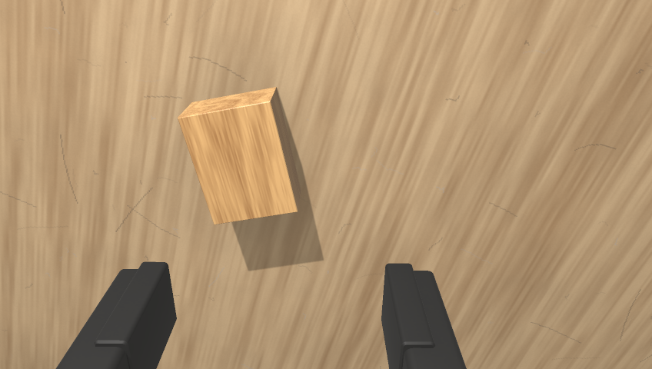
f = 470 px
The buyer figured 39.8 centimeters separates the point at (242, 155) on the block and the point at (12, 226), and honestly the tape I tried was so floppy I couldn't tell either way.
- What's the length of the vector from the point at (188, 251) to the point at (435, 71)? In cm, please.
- 18 centimeters
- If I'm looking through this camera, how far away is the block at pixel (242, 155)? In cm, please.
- 23.5 centimeters
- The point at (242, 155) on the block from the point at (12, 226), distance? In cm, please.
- 16.3 centimeters
